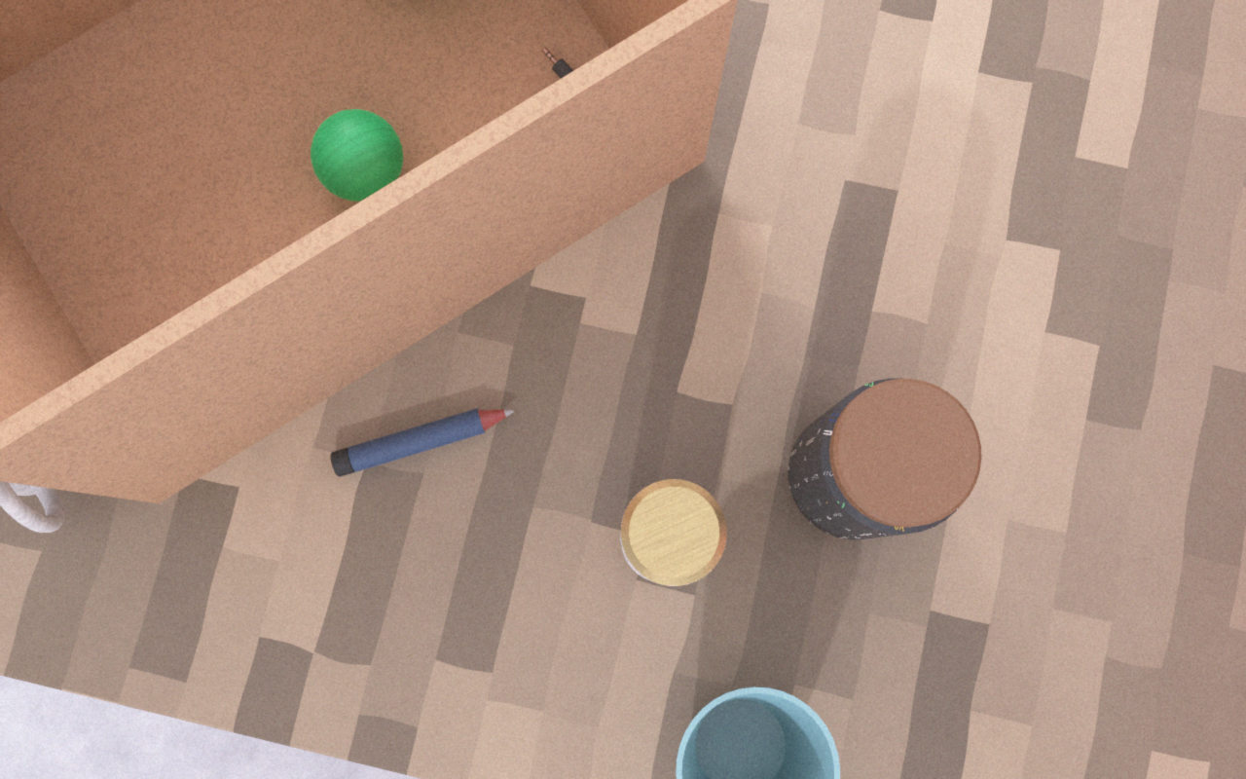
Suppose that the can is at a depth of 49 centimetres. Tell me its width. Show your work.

Distance from the camera: about 49.0 cm (as stated)
Opposite edges: (621, 532), (726, 532)
Size in pixels = 726 - 621 = 105 px
Focal length: about 1180 px
Actual size = distance from the camera * size in pixels / focal length = 49.0 * 105 / 1180 = 4.4 cm
